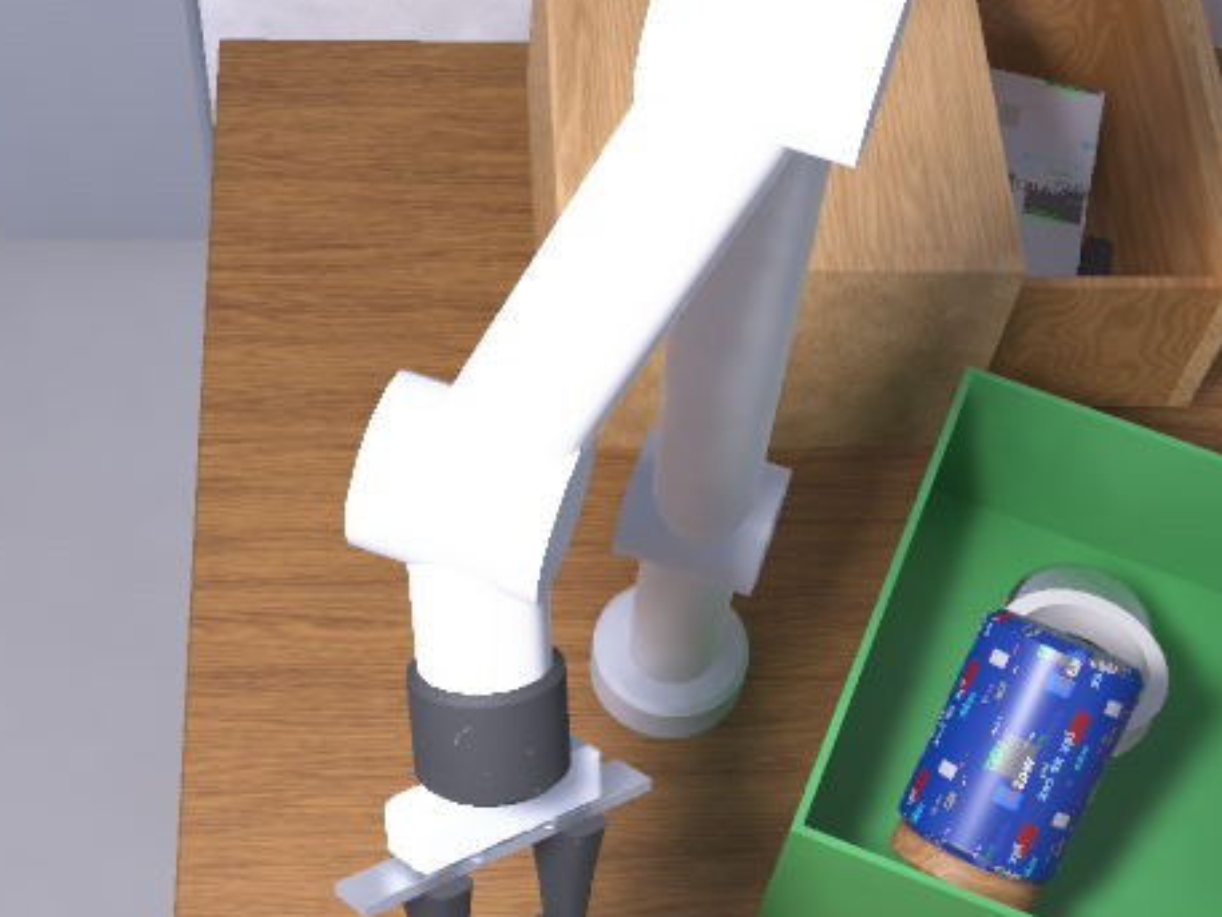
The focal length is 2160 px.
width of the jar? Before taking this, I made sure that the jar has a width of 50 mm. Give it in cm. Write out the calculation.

Actual size ~ 5.0 cm, as given
So the width is 5.0 cm.
